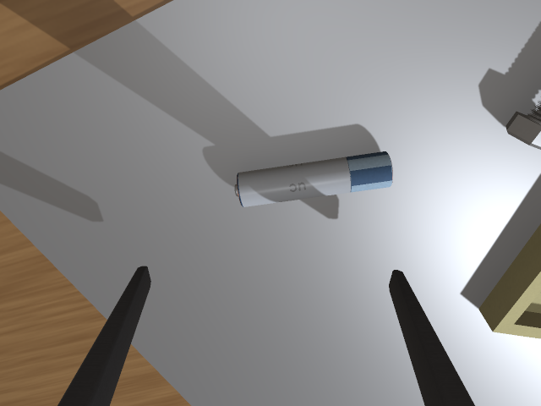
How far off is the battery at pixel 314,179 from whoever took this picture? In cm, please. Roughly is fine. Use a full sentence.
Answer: The depth of the battery at pixel 314,179 is 11 cm.
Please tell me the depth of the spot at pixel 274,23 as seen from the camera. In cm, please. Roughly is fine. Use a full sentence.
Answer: The camera is separated from the spot at pixel 274,23 by 9 cm.
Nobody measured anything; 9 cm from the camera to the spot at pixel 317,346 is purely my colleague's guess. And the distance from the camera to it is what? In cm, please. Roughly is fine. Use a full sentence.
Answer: Measured from the camera, the spot at pixel 317,346 is 16 cm away.
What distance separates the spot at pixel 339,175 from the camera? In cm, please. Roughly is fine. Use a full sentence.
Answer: Relative to the camera, the spot at pixel 339,175 sits at a depth of 11 cm.
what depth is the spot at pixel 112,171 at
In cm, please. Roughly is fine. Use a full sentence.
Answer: The camera sees the spot at pixel 112,171 at a depth of 12 cm.
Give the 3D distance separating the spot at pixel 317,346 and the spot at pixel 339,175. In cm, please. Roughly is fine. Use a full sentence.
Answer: The segment joining the spot at pixel 317,346 and the spot at pixel 339,175 has a length of 9 cm.
